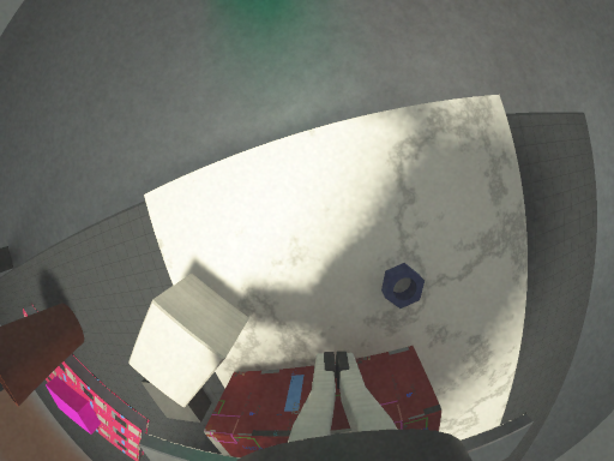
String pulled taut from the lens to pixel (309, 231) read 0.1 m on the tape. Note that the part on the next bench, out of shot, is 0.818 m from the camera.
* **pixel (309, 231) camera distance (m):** 0.1
